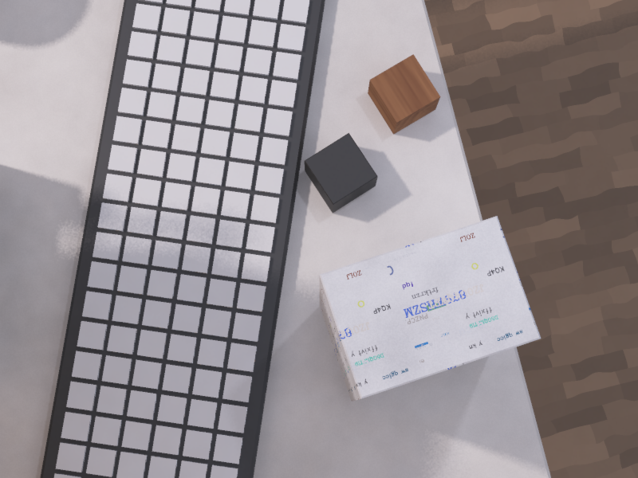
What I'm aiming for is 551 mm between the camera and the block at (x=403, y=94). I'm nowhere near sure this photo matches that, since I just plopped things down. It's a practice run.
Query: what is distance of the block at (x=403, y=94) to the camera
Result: 746 mm
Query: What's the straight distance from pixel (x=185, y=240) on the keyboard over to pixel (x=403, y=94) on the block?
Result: 166 mm
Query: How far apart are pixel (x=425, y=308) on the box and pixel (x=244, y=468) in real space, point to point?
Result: 210 mm
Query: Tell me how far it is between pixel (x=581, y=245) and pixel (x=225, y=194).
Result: 847 mm
